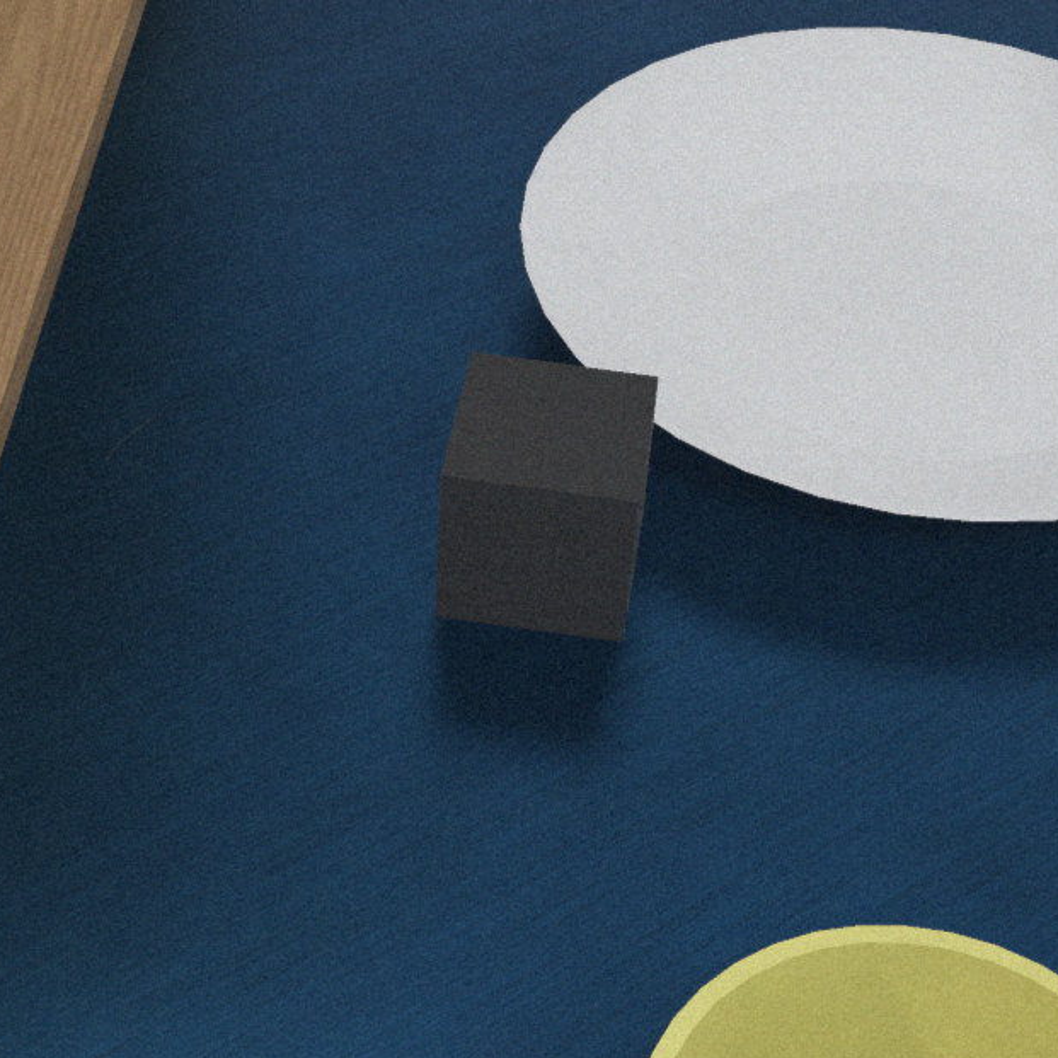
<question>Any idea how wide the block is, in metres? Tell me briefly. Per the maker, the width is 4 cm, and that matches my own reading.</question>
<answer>0.04 m wide.</answer>
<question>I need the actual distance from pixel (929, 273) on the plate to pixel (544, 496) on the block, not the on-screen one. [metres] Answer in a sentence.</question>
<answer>It comes to 0.159 m.</answer>
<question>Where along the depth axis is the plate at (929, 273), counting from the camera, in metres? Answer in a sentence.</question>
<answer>It's 0.603 m away.</answer>
